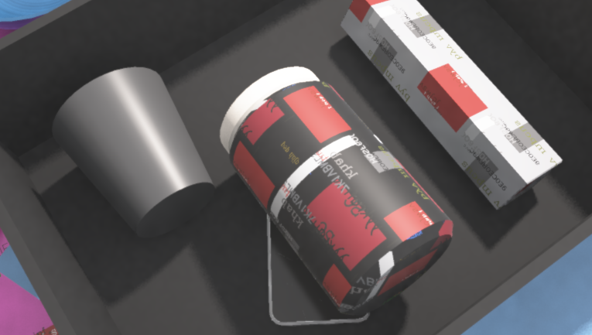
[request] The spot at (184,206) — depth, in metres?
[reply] 0.444
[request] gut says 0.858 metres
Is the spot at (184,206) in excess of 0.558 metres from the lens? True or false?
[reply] False
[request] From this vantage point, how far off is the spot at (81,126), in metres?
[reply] 0.427
